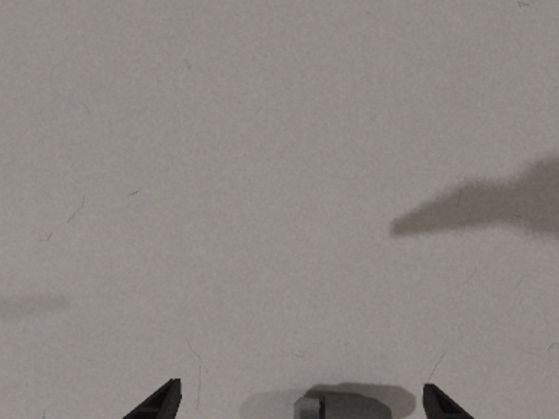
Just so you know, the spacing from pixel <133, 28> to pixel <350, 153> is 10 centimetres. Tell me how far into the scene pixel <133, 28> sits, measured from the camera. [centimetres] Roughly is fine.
roughly 20 centimetres
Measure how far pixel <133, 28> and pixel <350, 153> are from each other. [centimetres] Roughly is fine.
10 centimetres
